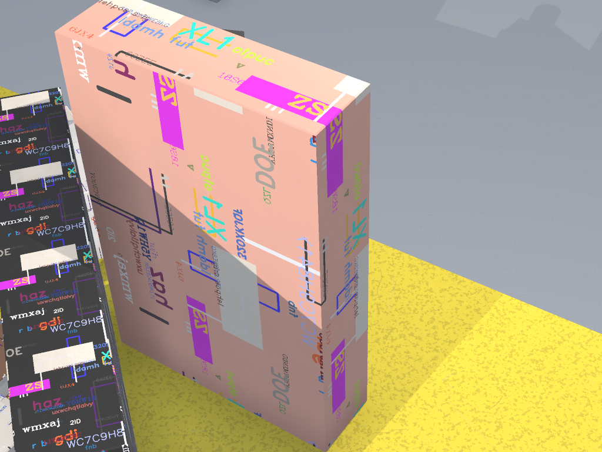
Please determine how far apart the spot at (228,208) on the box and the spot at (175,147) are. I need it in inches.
1.9 inches
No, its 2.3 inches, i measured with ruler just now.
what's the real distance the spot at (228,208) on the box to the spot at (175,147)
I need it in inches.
2.3 inches
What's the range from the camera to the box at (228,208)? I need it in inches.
32.3 inches
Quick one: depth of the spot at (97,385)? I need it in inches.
26.6 inches
